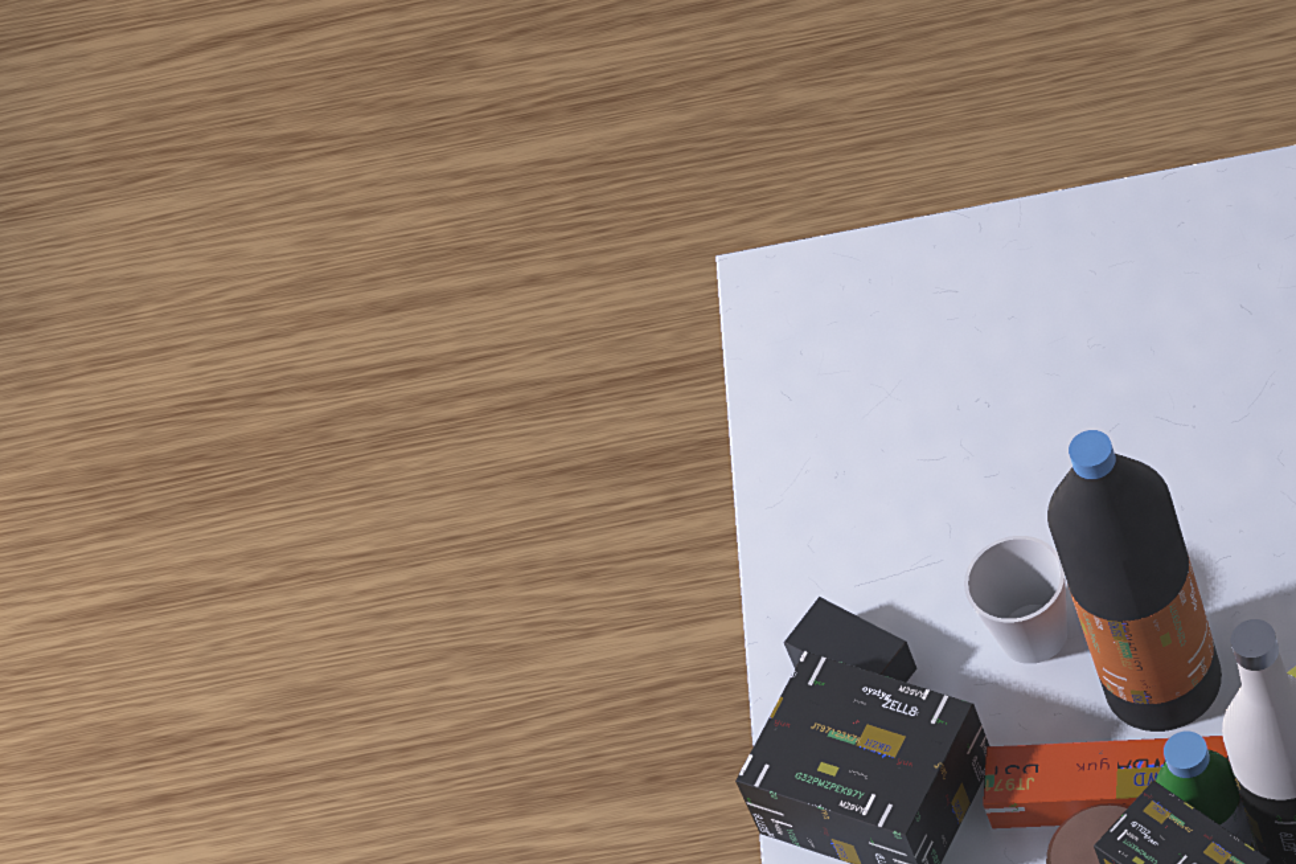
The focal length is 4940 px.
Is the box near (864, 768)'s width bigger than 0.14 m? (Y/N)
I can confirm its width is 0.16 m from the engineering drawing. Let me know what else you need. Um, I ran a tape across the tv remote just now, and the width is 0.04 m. Y.
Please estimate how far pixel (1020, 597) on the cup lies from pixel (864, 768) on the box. 0.21 m.
